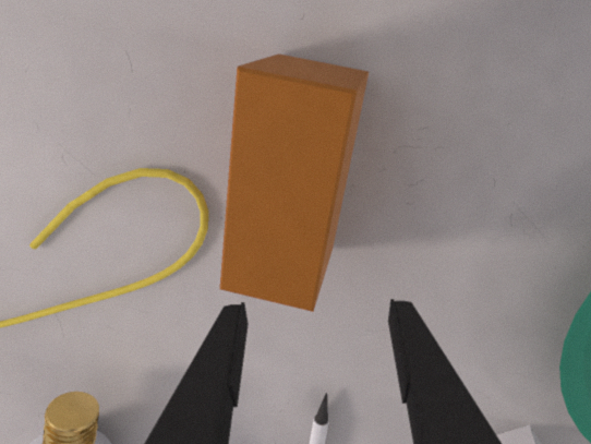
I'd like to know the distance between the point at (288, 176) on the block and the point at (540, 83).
Approximately 9.7cm
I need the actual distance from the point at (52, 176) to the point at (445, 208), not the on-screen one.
Approximately 17.6cm
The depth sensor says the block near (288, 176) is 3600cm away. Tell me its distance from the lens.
3600cm can't be right. It looks like about 13.9cm.
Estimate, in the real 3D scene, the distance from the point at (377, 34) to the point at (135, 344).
Approximately 19.6cm
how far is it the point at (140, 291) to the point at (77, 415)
Approximately 7.3cm
